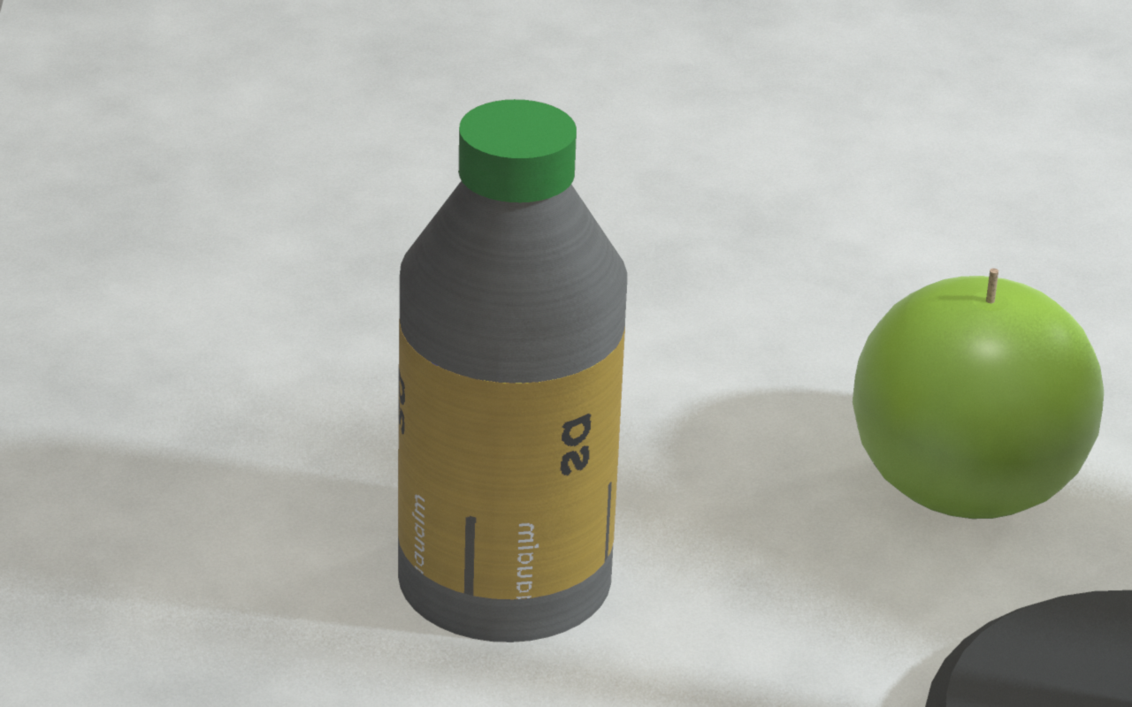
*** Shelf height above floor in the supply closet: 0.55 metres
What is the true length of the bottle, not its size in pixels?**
0.151 metres

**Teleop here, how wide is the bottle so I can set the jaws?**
0.059 metres

